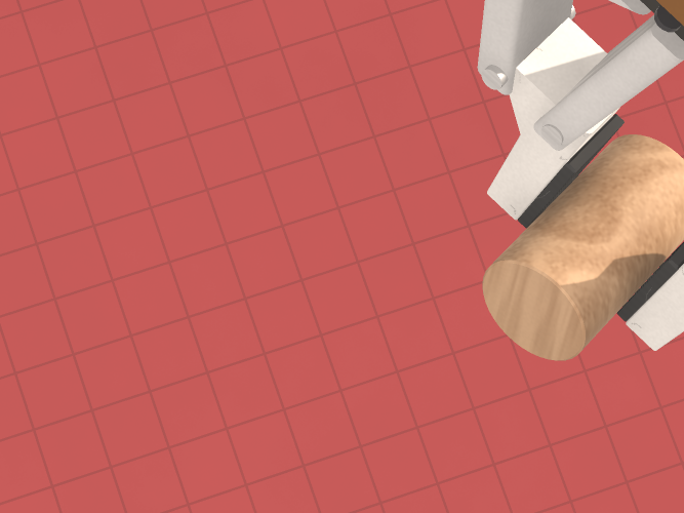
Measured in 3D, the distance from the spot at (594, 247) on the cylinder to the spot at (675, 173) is 2.6 centimeters.
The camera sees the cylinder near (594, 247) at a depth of 54.8 centimeters.
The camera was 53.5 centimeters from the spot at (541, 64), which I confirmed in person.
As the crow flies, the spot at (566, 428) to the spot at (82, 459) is 24.5 centimeters.
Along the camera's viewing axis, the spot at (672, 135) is 153.4 centimeters out.
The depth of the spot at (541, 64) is 53.5 centimeters.
